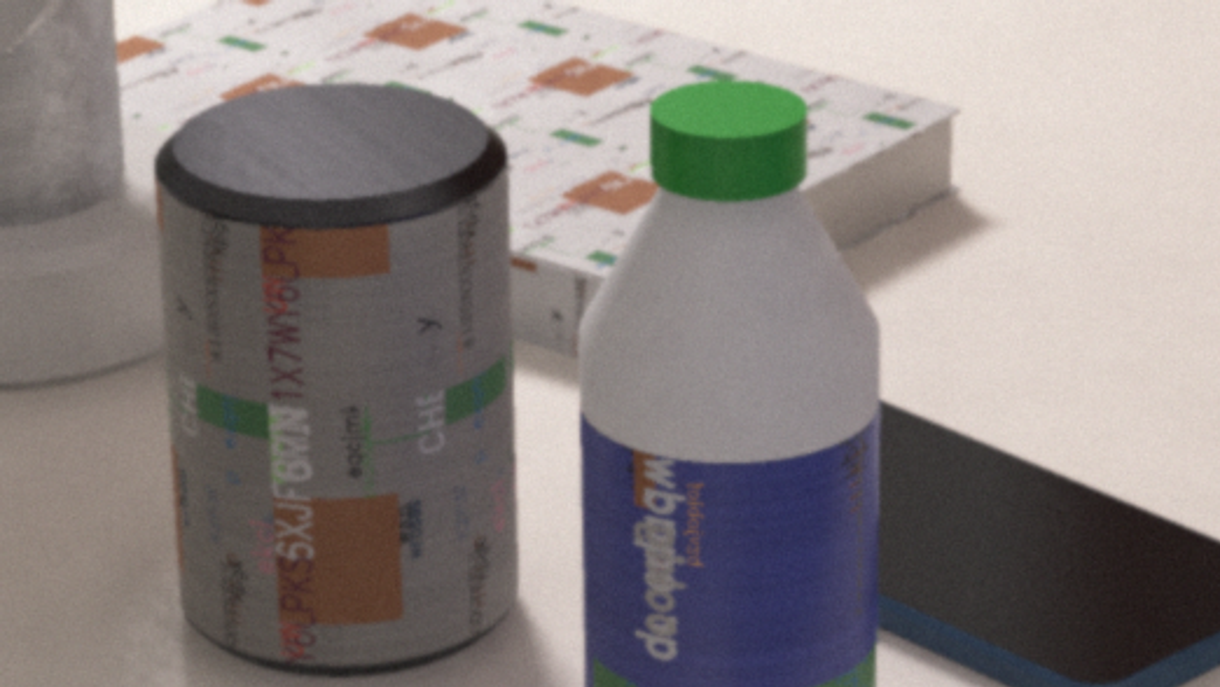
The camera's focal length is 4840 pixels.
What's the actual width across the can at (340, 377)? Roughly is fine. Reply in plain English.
Just about 7 cm.
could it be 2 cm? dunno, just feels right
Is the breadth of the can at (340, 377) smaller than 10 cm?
Yes
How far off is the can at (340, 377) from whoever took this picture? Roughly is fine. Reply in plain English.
The can at (340, 377) sits about 100 cm away.
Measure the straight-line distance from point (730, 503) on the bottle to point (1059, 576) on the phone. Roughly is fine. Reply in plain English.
Somewhere around 15 cm.
